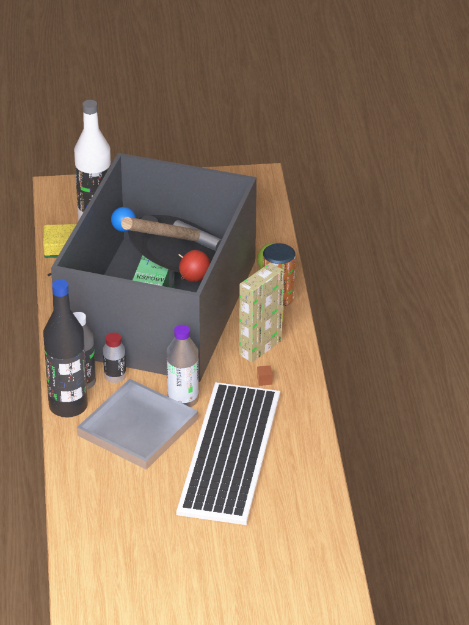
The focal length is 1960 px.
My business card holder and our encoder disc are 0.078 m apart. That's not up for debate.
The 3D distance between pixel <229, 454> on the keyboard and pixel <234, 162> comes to 2.1 m.
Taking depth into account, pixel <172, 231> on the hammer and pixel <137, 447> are 0.5 m apart.
